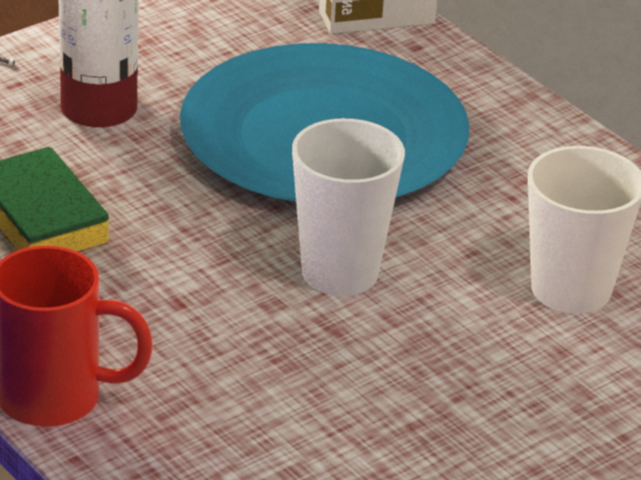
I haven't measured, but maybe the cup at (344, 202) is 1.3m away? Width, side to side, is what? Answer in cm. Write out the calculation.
Depth: about 177.5 cm
Edge pixels: (297, 207), (392, 207)
Span in the image = 392 - 297 = 95 px
Focal length: about 2560 px
Real span = depth * span in the image / focal length = 177.5 * 95 / 2560 = 6.6 cm
